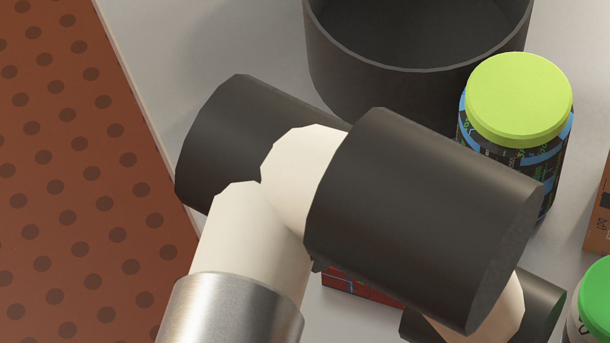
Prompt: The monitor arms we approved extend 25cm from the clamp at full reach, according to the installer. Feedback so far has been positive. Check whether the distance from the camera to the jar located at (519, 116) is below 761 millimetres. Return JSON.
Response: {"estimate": false}

